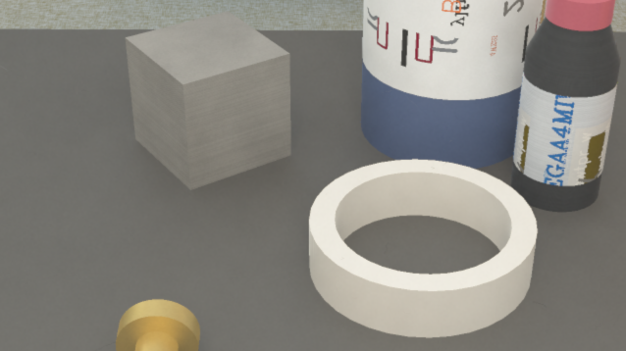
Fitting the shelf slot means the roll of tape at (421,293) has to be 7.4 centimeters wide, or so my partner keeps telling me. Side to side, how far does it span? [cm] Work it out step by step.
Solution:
Depth ≈ 46.8 cm
Edge pixels: (309, 248), (534, 248)
Size in the image = 534 - 309 = 225 px
Focal length ≈ 1120 px
True size = depth × size in the image / focal length = 46.8 × 225 / 1120 = 9.4 cm
